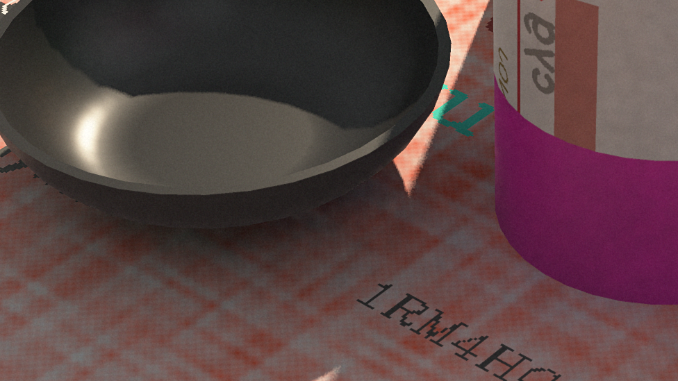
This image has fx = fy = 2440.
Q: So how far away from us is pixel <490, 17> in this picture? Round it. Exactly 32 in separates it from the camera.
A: 32 in
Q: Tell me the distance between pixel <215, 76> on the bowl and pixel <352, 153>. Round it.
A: around 4 in
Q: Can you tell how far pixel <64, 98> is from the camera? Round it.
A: around 30 in
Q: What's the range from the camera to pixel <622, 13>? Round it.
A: around 25 in
